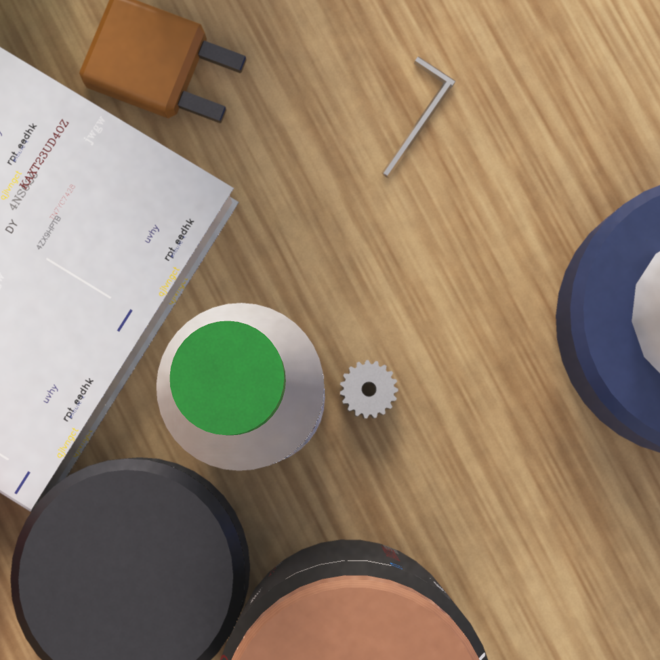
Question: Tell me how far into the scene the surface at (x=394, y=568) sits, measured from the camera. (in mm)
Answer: 359mm

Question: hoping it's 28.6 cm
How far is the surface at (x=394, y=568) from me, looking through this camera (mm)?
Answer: 359mm

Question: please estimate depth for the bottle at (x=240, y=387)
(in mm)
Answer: 300mm

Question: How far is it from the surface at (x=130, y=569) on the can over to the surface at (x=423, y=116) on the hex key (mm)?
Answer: 209mm

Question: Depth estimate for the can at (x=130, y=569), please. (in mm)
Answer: 411mm

